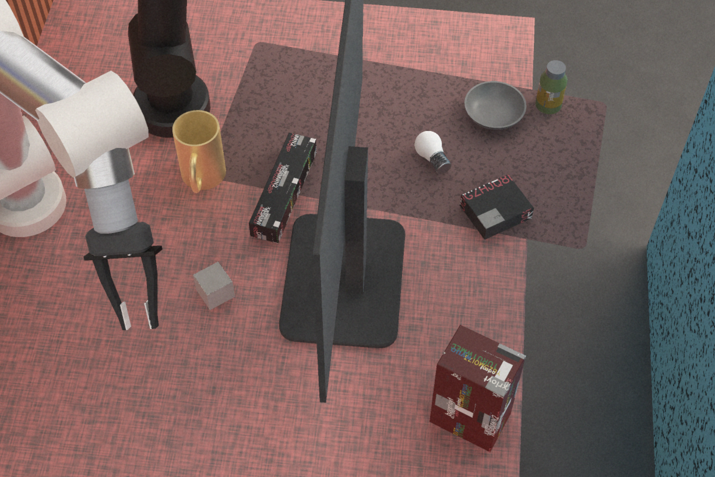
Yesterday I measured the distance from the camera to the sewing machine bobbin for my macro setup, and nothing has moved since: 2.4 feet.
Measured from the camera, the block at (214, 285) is 5.4 feet away.
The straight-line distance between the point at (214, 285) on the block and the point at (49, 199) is 1 foot.
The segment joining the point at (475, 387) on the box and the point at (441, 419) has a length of 0.4 feet.
